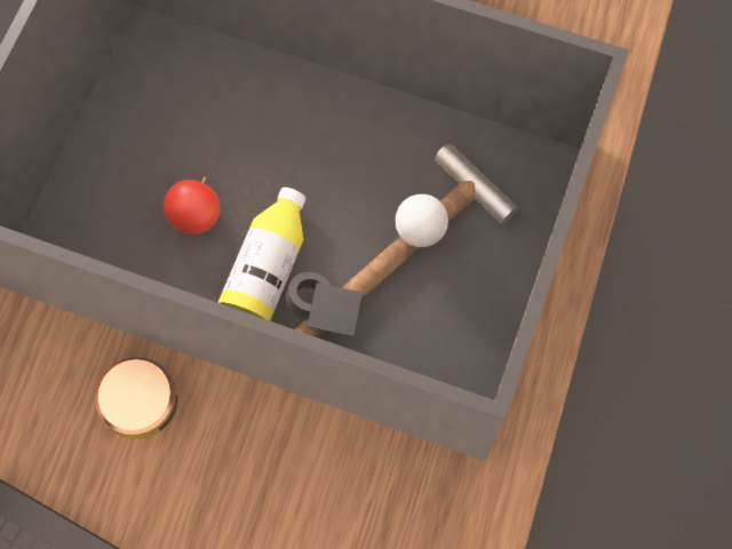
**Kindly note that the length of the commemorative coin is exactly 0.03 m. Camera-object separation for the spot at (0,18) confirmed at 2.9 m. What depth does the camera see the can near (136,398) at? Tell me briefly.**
The camera is 1.66 m from the can near (136,398).

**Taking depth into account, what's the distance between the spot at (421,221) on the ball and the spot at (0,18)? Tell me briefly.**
I get 1.66 m.

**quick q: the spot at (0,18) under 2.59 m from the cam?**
No

